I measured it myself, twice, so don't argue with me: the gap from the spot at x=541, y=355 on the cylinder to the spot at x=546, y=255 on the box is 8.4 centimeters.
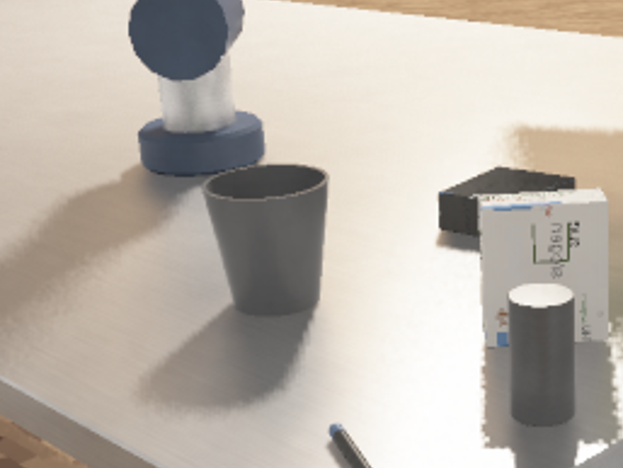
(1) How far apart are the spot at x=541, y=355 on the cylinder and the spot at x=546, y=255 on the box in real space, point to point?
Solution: 8.4 centimeters.
